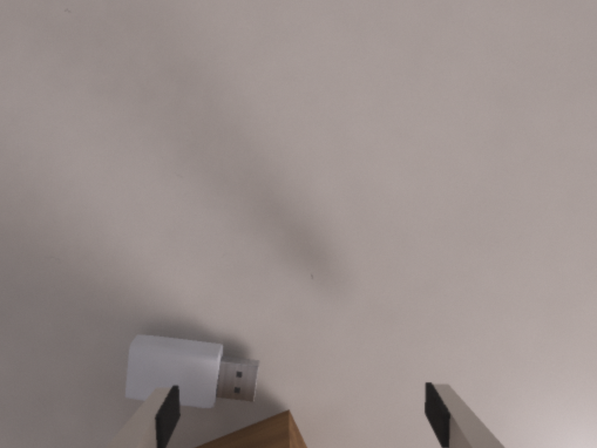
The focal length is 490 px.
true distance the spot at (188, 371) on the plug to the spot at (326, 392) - 4.5 cm
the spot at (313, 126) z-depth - 14.3 cm
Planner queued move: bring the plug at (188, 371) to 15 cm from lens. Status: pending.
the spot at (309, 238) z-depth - 14.9 cm
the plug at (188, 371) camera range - 14.6 cm
